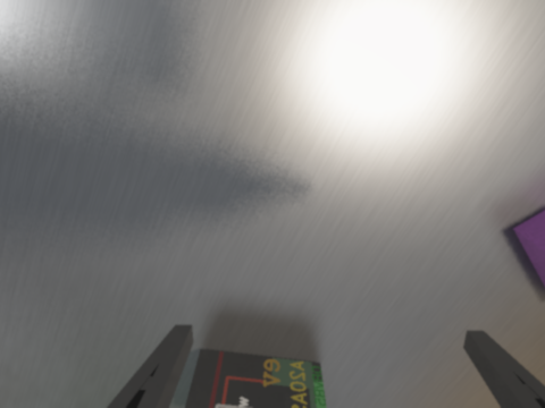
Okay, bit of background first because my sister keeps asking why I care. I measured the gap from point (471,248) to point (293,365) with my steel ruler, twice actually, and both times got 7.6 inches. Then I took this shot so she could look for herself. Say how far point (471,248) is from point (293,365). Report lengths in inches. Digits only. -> 7.6
